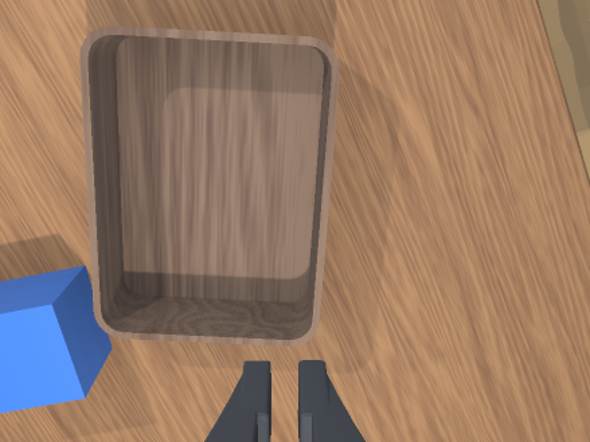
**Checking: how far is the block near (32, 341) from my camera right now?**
I'd estimate 0.32 metres.

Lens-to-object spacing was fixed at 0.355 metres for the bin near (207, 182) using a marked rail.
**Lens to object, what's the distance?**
The answer is 0.355 metres.

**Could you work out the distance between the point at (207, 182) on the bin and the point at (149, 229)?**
I get 0.046 metres.

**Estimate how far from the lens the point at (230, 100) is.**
That's 0.342 metres.

